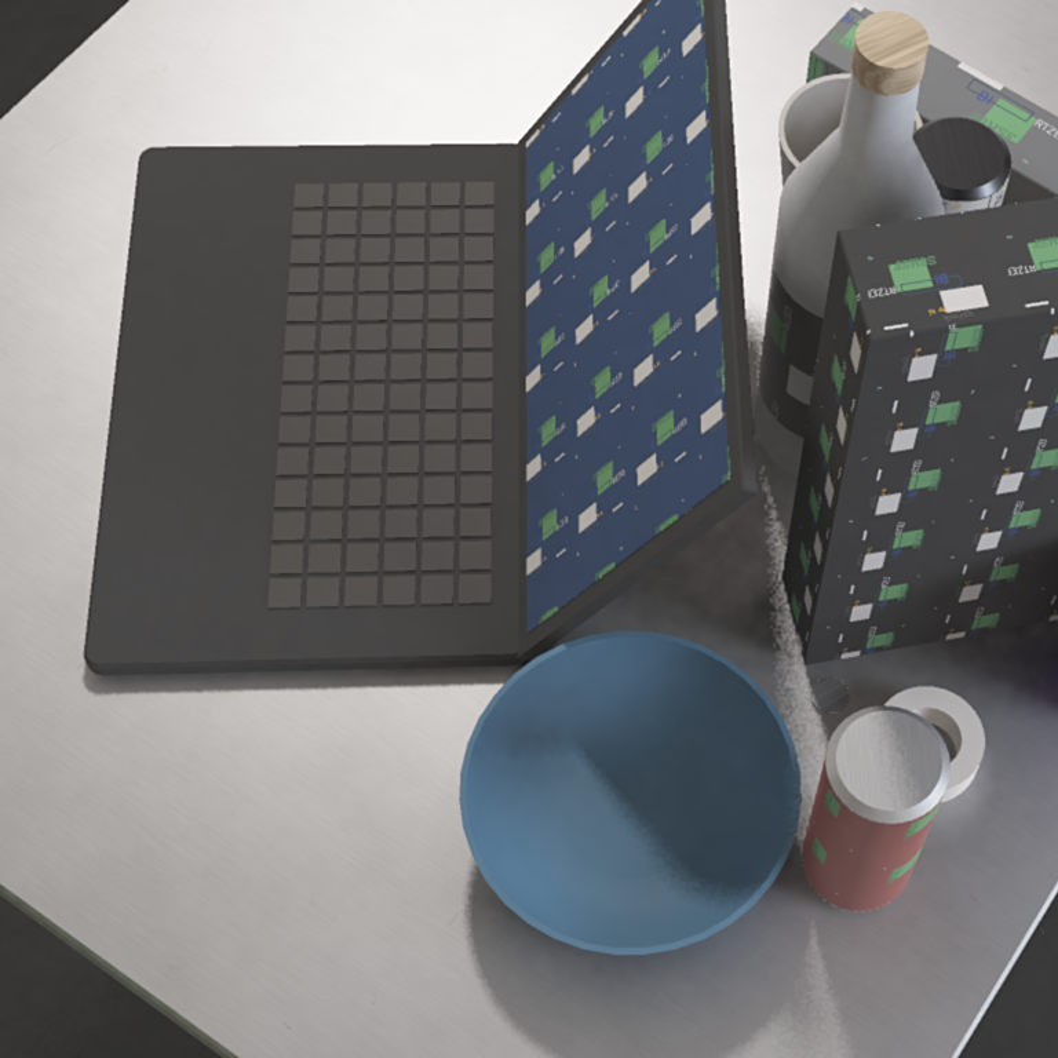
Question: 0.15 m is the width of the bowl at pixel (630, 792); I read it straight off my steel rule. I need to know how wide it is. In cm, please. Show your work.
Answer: Physical span = 15.0 cm (as stated)
No estimate is needed, so the answer is 15.0 cm.
